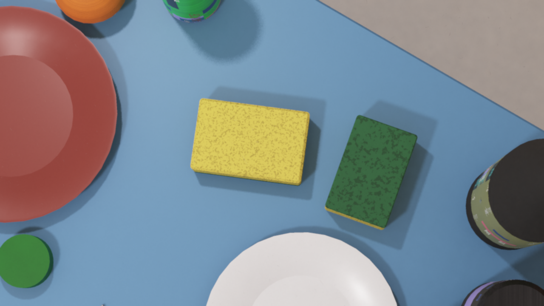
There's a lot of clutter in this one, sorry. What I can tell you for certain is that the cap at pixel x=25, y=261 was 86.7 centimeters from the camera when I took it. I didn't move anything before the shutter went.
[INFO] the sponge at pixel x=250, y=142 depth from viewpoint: 86.2 centimeters.
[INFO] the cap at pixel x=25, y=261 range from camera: 86.7 centimeters.
